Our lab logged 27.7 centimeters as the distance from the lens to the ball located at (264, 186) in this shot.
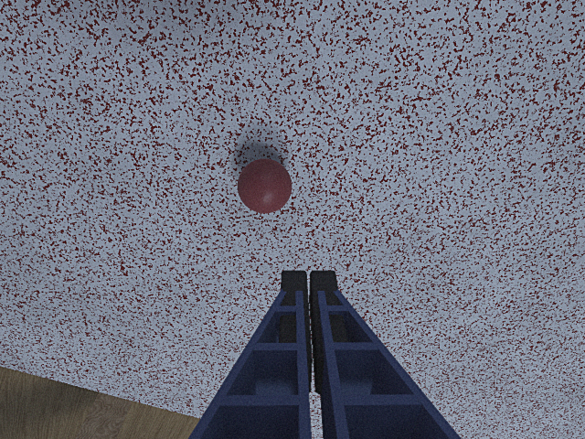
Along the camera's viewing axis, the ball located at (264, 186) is 27.7 centimeters out.
